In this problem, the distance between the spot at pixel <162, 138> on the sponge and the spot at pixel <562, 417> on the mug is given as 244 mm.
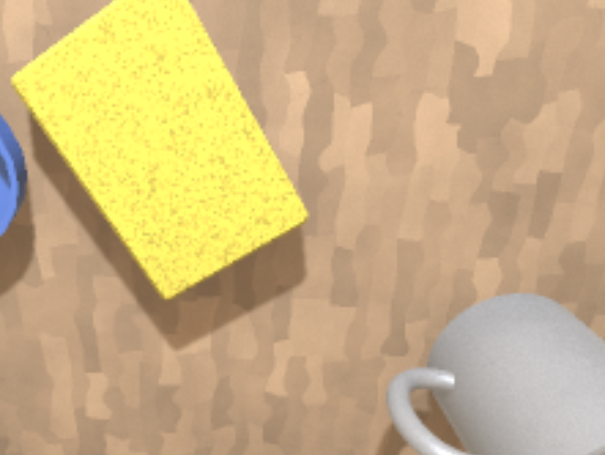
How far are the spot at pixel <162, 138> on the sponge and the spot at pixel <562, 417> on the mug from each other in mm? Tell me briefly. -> It's 244 mm.
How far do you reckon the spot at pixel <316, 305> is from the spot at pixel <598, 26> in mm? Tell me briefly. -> Straight line: 211 mm.
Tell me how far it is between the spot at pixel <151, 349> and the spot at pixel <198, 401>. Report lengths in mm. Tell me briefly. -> Straight line: 53 mm.
